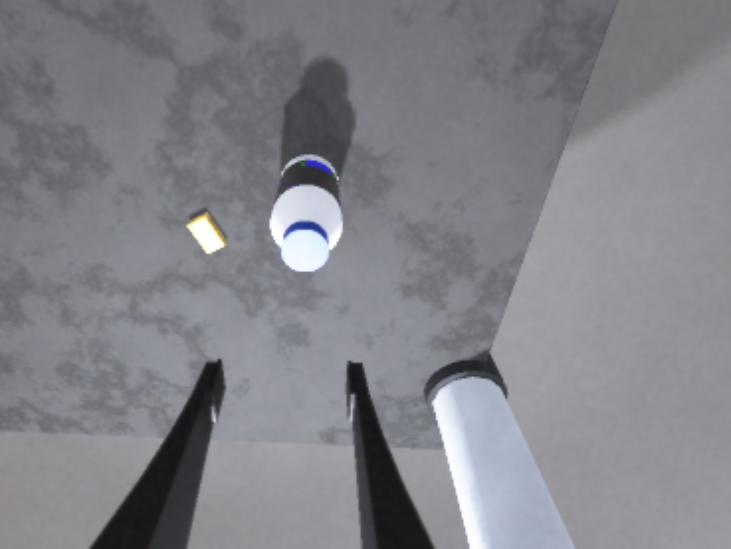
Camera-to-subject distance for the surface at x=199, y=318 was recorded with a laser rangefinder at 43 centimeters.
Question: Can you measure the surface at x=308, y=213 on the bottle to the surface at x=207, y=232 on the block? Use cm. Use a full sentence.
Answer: Between the surface at x=308, y=213 on the bottle and the surface at x=207, y=232 on the block, the distance is 14 centimeters.

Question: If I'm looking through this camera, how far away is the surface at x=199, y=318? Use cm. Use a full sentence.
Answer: The surface at x=199, y=318 has a depth from the camera of 43 centimeters.

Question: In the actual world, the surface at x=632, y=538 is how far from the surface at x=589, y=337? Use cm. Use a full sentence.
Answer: The Euclidean distance from the surface at x=632, y=538 to the surface at x=589, y=337 measures 132.5 centimeters.

